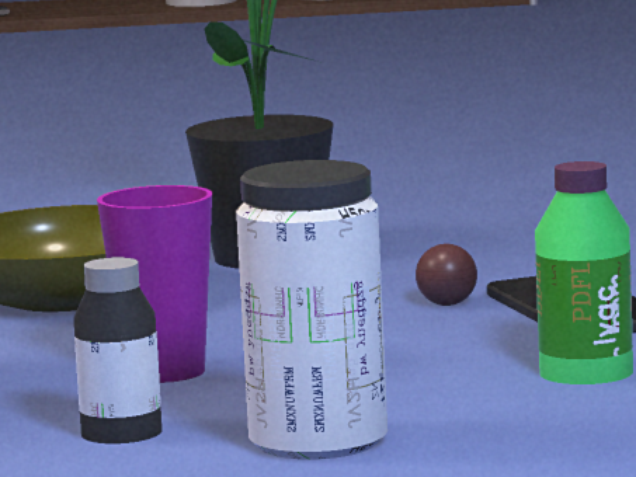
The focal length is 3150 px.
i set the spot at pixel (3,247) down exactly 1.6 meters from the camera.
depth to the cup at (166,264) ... 1.37 meters
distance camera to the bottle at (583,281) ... 1.34 meters
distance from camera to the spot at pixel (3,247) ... 1.6 meters
